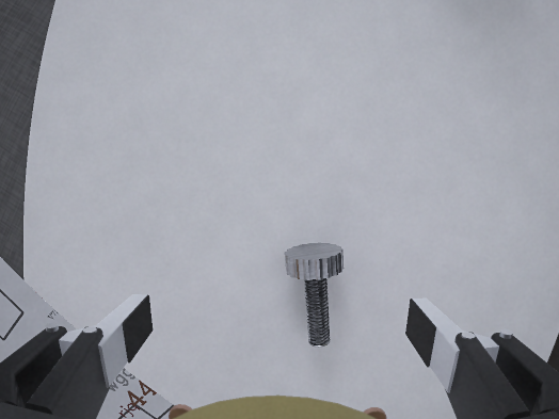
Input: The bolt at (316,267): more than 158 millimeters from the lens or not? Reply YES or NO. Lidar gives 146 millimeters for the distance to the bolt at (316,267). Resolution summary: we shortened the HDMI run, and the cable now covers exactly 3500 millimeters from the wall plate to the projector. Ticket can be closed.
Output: NO
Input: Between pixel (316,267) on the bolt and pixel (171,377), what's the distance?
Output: 91 millimeters
